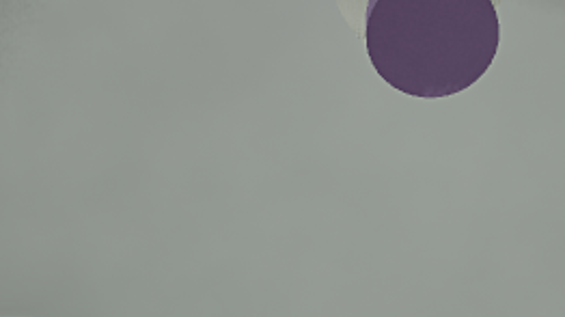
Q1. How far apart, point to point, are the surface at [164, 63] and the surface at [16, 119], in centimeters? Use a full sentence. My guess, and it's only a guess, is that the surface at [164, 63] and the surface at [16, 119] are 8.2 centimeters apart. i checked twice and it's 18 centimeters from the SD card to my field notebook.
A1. As the crow flies, the surface at [164, 63] to the surface at [16, 119] is 7.5 centimeters.

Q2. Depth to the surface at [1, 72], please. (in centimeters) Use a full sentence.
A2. The surface at [1, 72] is at a depth of 34.8 centimeters.

